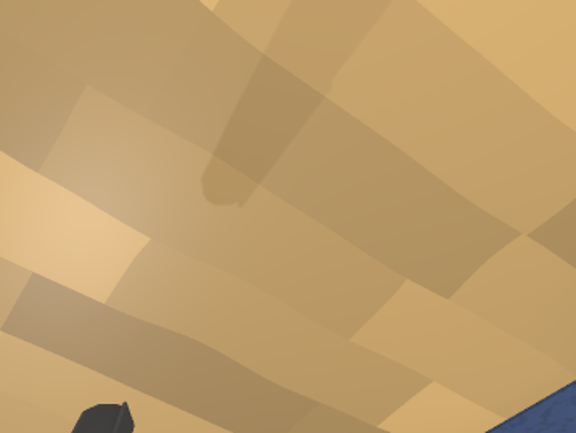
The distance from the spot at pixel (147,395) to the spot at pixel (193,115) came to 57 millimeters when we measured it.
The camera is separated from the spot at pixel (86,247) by 103 millimeters.
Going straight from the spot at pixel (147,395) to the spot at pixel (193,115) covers 57 millimeters.
